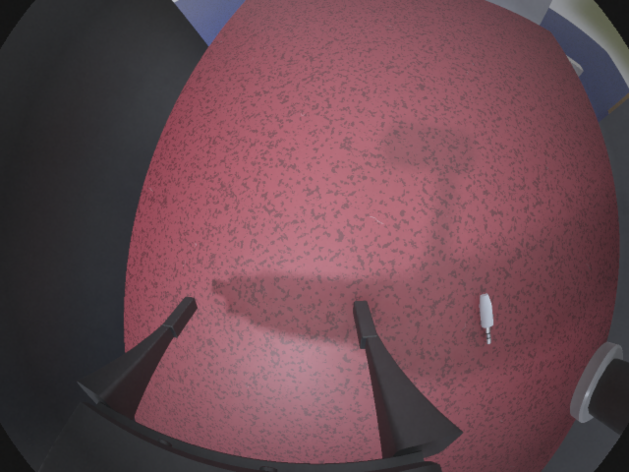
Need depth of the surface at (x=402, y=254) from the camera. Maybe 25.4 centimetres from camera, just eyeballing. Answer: 13.4 centimetres or so.
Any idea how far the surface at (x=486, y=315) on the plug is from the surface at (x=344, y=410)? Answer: I'd say 11.5 centimetres.
